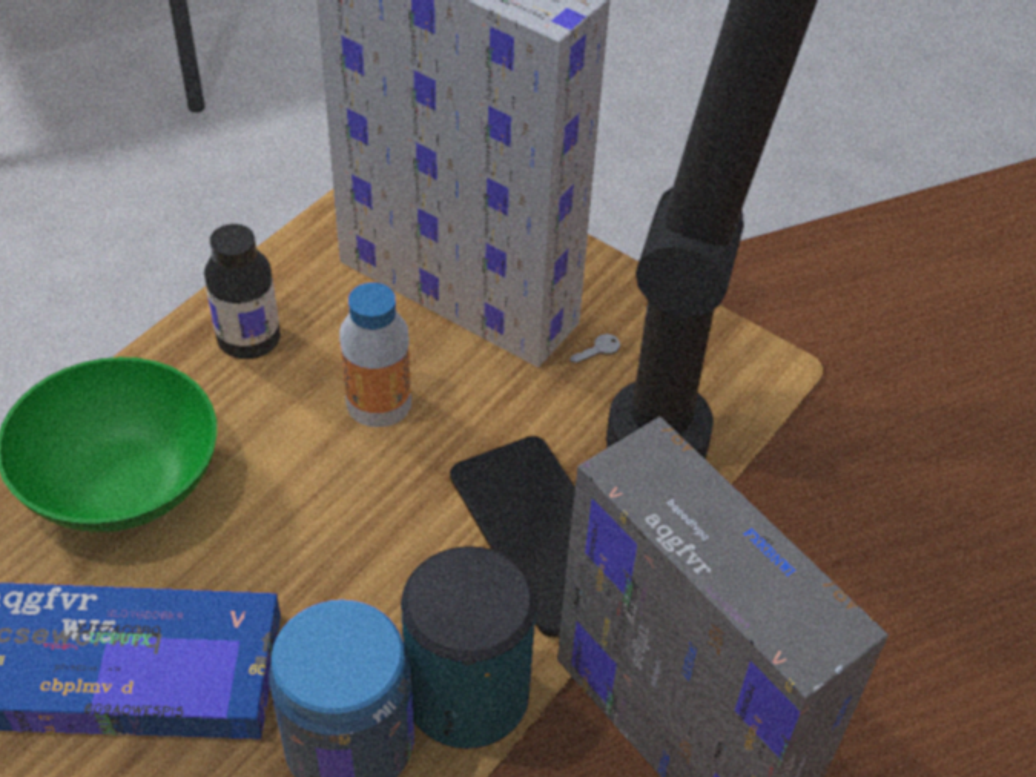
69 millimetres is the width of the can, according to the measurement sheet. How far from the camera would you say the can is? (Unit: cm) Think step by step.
Physical span = 6.9 cm, as given
Opposite edges: (405, 648), (533, 648)
Span in the image = 533 - 405 = 128 px
Focal length ≈ 1430 px
Distance = focal length × physical span / span in the image = 1430 × 6.9 / 128 = 77.1 cm
